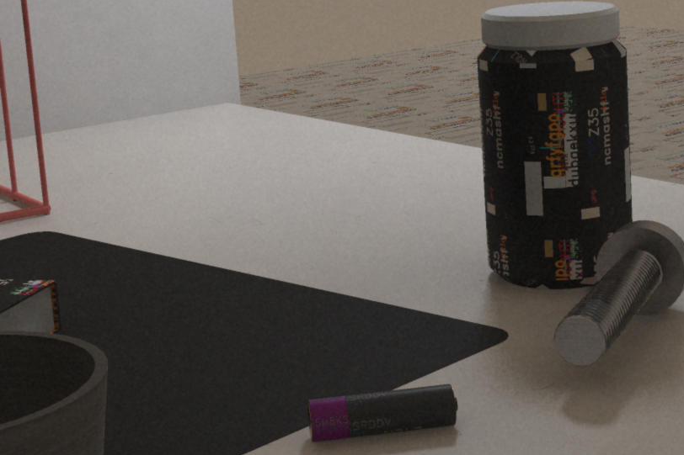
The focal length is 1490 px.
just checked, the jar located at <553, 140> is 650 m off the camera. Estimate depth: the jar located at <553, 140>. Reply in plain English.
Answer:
650 m can't be right. It looks like about 651 millimeters.
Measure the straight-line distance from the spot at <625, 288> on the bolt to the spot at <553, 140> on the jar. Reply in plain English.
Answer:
I'd say 96 millimeters.
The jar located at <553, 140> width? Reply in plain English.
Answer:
Probably around 66 millimeters.
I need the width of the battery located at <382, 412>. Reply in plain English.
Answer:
Something like 14 millimeters.
